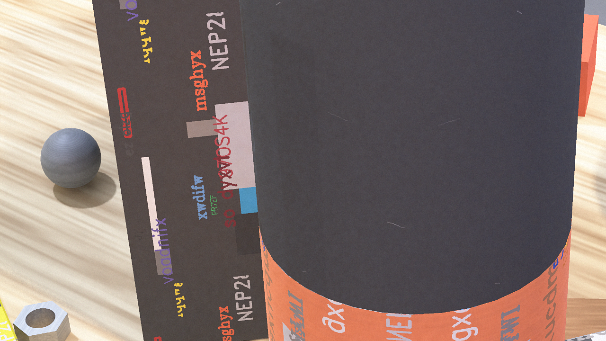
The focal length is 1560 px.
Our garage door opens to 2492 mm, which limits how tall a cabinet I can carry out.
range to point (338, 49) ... 363 mm
